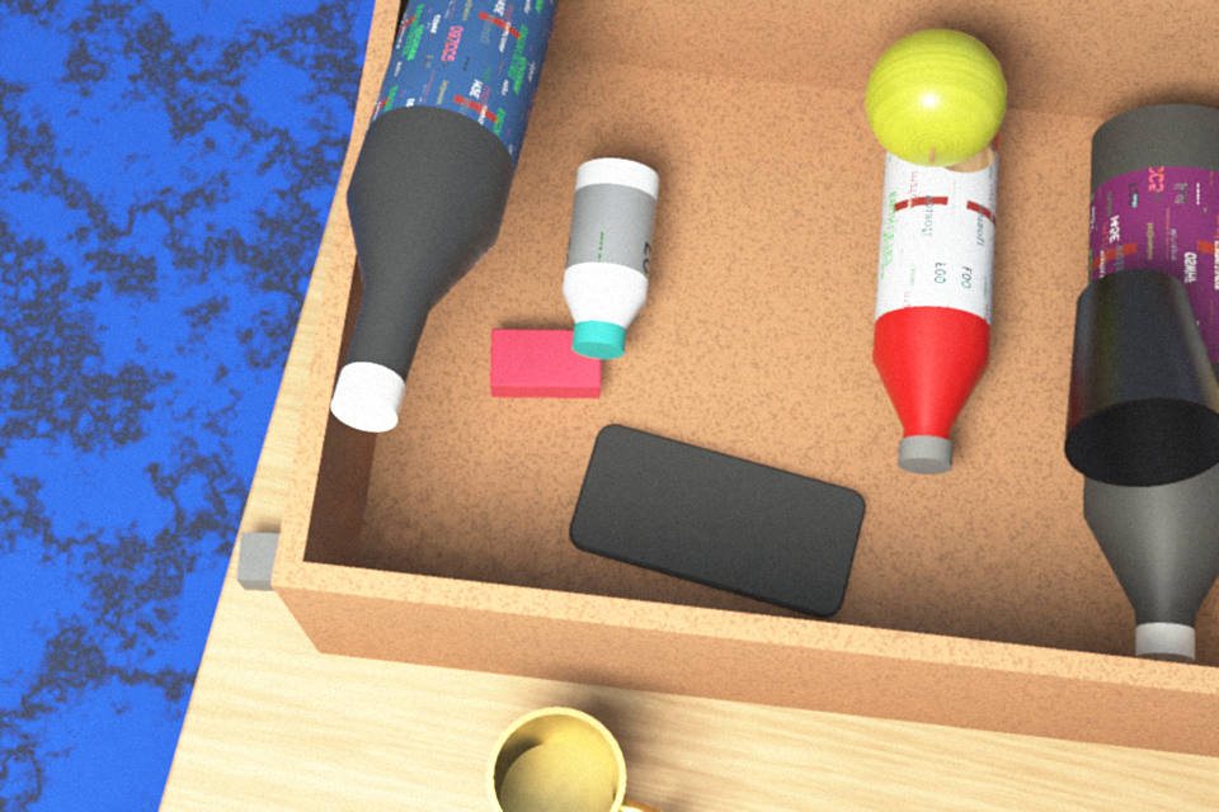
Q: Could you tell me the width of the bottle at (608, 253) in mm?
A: Around 47 millimetres across.
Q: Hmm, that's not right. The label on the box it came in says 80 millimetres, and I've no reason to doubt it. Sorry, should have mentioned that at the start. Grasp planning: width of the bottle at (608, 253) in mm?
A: 80 millimetres wide.
